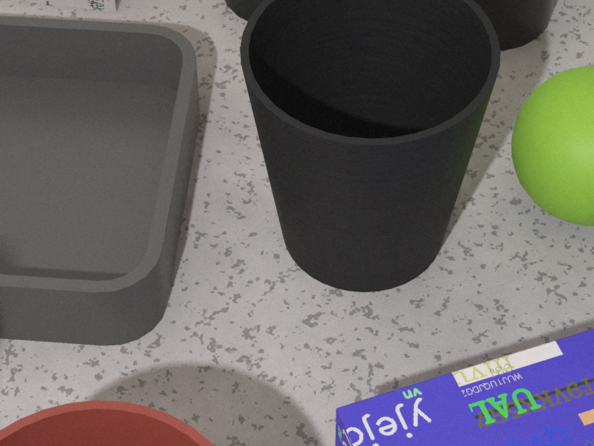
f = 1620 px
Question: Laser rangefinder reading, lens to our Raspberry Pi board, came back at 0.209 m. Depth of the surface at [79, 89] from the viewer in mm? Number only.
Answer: 692

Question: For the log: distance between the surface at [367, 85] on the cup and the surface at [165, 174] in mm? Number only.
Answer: 86

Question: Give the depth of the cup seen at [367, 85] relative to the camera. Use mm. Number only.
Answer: 633

